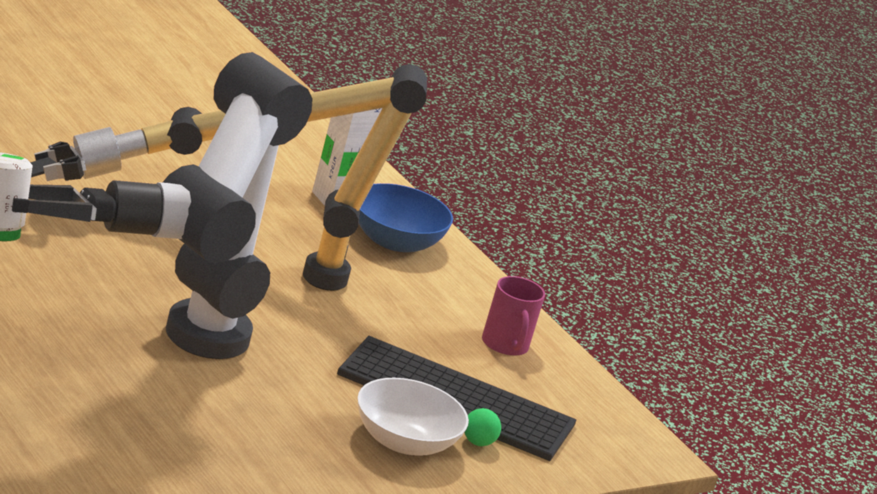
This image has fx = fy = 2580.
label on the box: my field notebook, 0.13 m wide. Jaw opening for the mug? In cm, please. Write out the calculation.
Depth ~ 414.6 cm
Edge pixels: (490, 308), (536, 322)
Span in the image = sqrt((536 - 490)**2 + (322 - 308)**2) = 48 px
Actual span = depth * span in the image / focal length = 414.6 * 48 / 2580 = 7.7 cm
